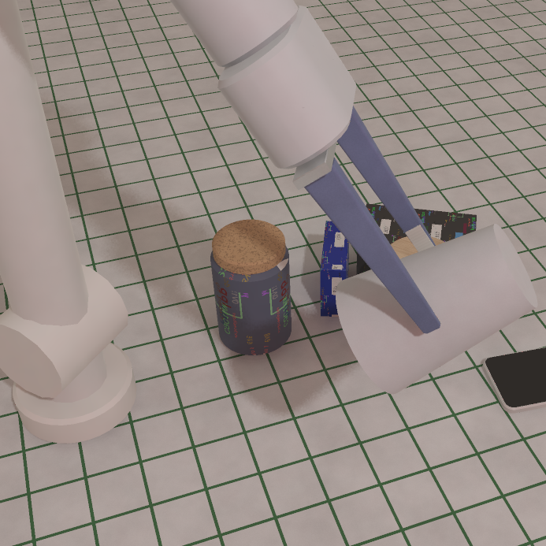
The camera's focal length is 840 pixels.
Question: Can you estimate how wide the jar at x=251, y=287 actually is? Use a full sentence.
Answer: In reality, the jar at x=251, y=287 is 7.6 cm wide.

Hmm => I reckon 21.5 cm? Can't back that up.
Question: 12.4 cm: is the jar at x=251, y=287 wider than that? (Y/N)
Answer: N

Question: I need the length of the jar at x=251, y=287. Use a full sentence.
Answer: The span of the jar at x=251, y=287 along its longest direction is 14.3 cm.

